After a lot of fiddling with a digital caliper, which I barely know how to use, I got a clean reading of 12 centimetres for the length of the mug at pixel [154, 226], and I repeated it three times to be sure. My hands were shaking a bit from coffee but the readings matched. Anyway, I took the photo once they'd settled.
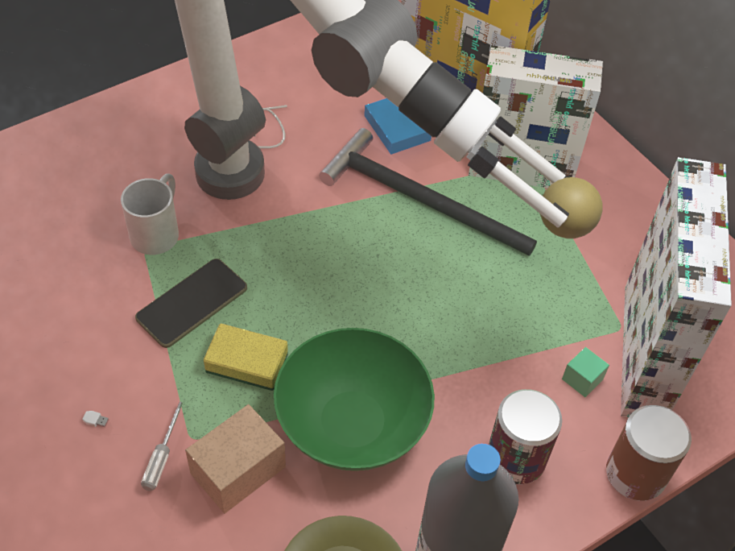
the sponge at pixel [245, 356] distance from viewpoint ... 150.4 centimetres.
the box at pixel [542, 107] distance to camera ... 160.7 centimetres.
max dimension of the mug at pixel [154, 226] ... 12 centimetres.
